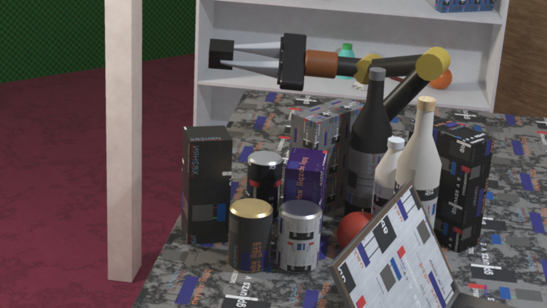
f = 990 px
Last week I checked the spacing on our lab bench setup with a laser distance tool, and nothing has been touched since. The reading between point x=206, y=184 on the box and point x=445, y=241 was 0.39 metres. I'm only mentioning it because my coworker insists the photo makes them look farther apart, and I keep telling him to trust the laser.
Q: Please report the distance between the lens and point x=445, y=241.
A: 1.56 metres
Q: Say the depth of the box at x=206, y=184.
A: 1.49 metres
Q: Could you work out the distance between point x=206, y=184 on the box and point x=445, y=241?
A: 0.39 metres
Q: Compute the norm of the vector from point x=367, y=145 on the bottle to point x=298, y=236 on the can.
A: 0.22 metres
